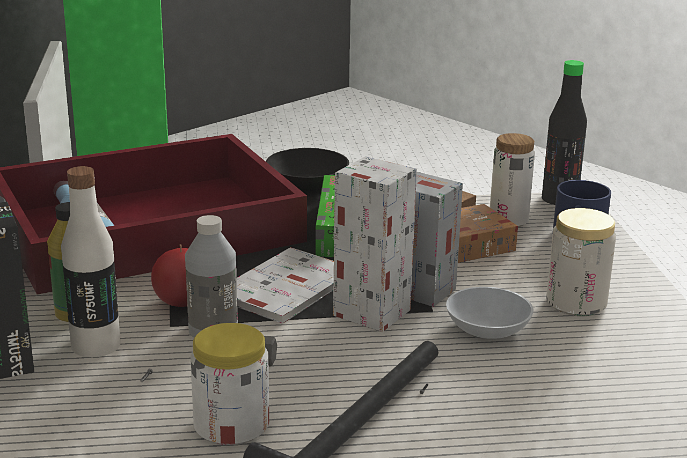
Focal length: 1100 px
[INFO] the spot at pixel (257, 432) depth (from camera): 46 inches
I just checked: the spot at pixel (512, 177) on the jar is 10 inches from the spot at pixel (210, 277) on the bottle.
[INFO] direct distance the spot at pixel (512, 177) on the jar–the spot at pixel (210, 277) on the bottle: 10 inches
